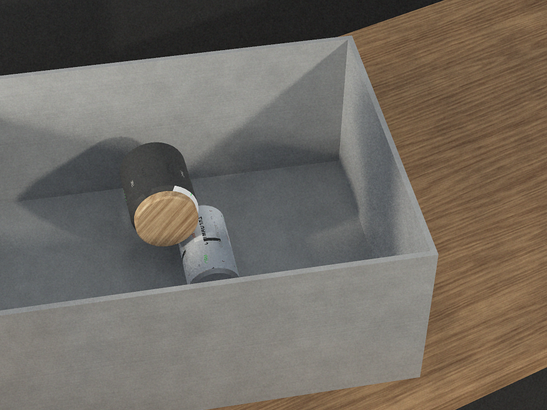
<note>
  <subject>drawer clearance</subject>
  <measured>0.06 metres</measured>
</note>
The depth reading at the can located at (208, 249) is 1.86 metres.
